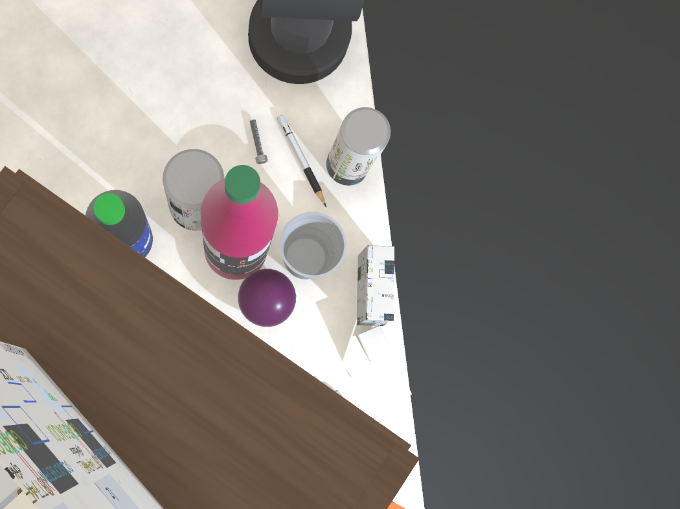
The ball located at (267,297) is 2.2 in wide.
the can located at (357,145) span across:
1.7 in
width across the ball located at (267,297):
2.2 in
